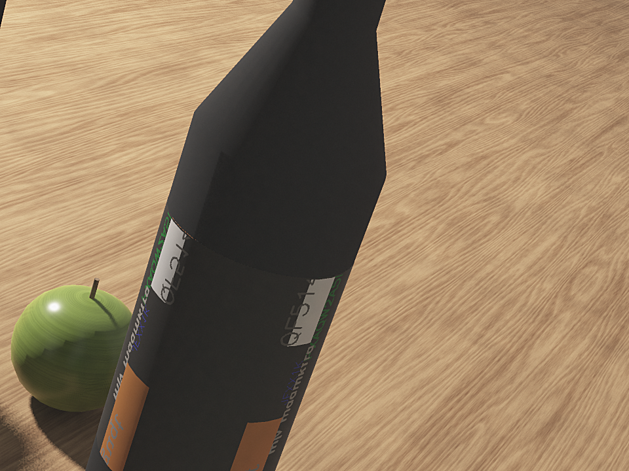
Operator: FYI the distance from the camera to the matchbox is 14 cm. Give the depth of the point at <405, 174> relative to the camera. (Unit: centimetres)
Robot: 104.2 cm
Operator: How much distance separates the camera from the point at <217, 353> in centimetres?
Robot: 46.1 cm
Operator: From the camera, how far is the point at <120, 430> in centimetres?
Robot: 49.2 cm
